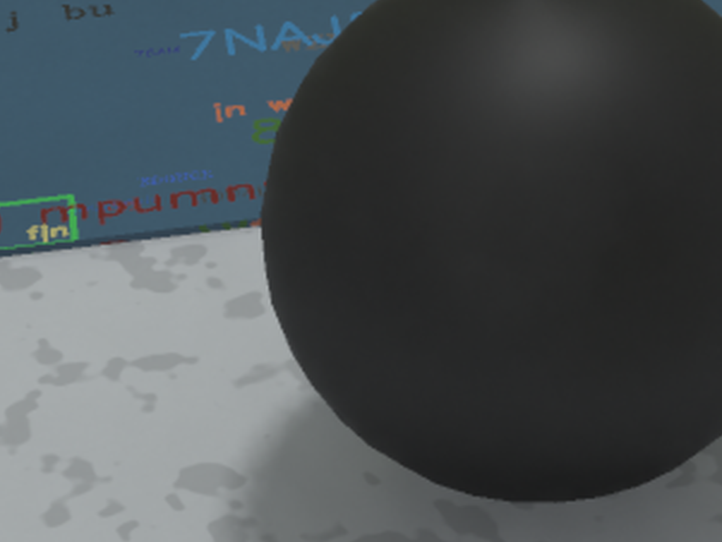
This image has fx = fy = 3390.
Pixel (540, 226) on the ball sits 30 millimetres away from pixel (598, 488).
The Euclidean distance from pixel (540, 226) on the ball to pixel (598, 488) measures 30 millimetres.
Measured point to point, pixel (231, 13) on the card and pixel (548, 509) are 100 millimetres apart.
